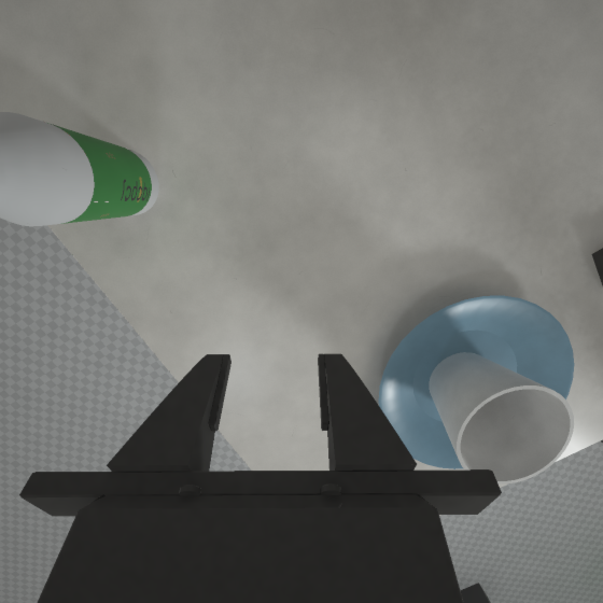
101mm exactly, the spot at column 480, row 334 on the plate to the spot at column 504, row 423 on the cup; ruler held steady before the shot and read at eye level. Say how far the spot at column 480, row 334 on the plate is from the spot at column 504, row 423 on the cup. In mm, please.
101

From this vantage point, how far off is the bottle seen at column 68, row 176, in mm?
182

